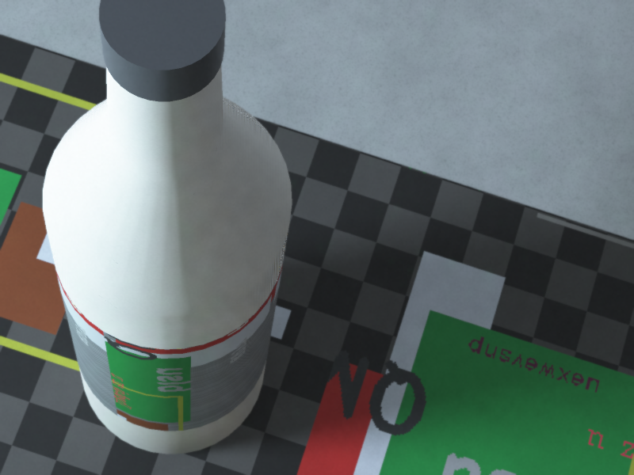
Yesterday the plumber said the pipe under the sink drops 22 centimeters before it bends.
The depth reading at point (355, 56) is 141.1 centimeters.
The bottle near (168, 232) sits 43.8 centimeters from the camera.
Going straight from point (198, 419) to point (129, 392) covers 4.3 centimeters.
